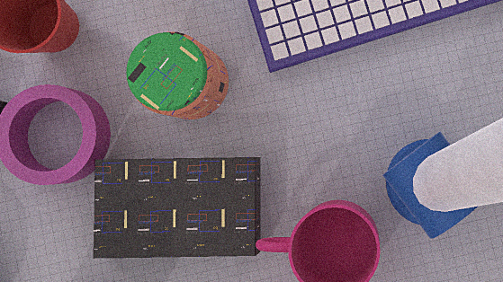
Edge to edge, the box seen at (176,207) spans 0.1 m.
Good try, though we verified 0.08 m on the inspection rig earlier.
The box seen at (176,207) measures 0.08 m across.
